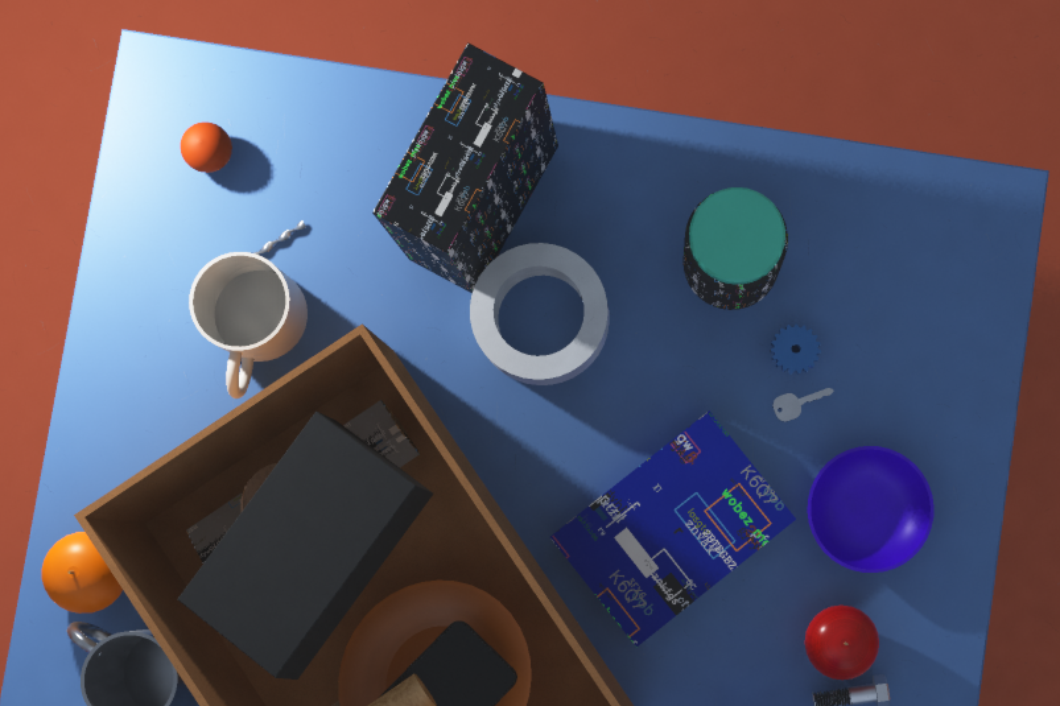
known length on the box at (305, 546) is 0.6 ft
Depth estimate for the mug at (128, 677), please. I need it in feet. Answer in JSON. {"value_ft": 5.2}
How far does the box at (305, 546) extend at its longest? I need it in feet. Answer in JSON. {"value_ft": 0.6}
